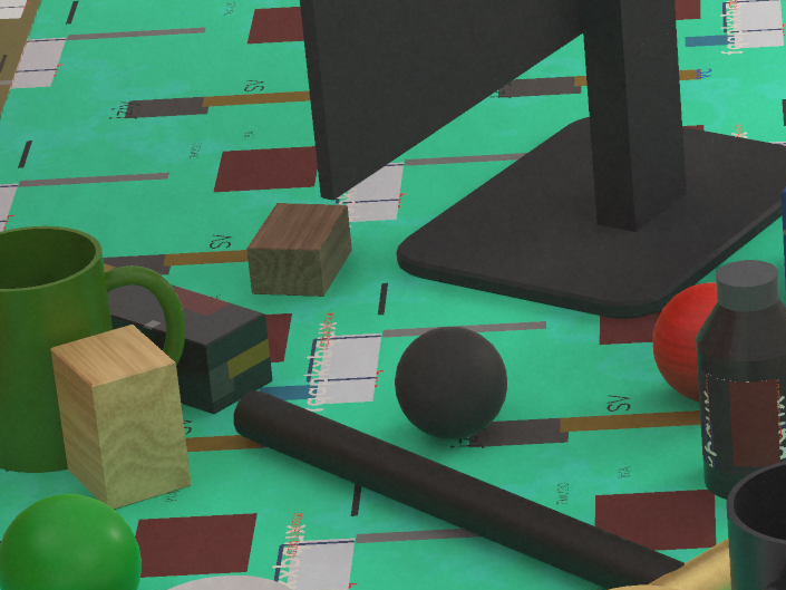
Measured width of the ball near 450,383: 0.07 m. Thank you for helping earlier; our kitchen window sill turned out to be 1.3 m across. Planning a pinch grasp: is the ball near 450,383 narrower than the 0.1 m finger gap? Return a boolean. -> true
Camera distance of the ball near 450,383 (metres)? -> 2.57 m
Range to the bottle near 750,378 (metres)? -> 2.48 m
